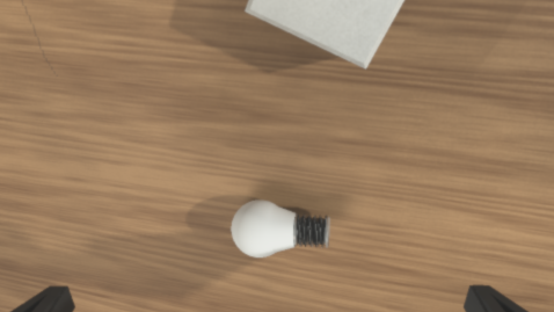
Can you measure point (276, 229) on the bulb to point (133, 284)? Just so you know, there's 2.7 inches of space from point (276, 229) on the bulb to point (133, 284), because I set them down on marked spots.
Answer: 2.7 inches
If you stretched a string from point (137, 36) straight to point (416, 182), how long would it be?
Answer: 3.1 inches
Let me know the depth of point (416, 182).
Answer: 4 inches
